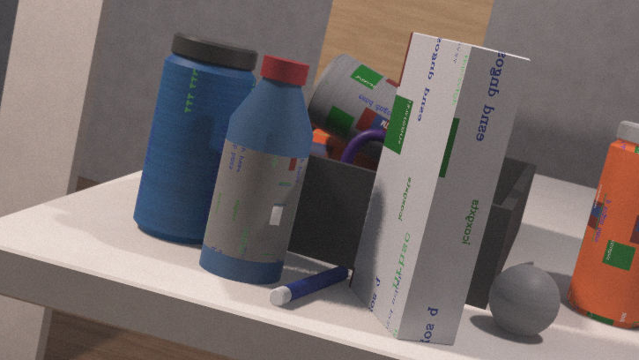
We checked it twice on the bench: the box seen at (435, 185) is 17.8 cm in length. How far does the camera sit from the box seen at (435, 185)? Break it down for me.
Physical size = 17.8 cm (given)
Edges: (397, 339), (471, 44)
Apparent size = sqrt((471 - 397)^2 + (339 - 44)^2) = 304 px
Focal length: about 930 px
Depth = focal length * physical size / apparent size = 930 * 17.8 / 304 = 54.5 cm
